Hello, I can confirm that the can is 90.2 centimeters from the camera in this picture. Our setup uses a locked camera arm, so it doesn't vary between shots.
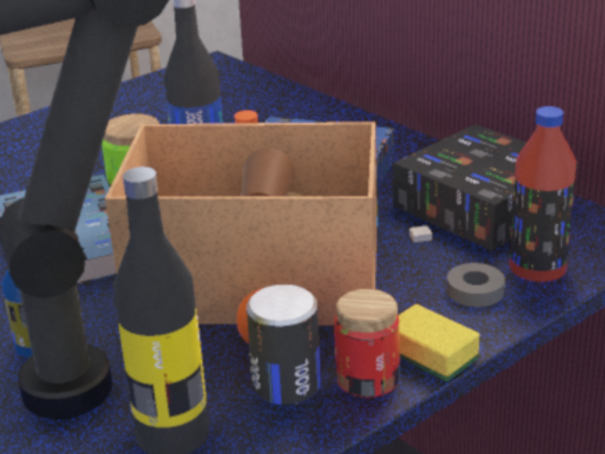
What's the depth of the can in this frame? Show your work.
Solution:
Distance from the camera ≈ 90.2 cm, as given
No estimate is needed, so the answer is 90.2 cm.
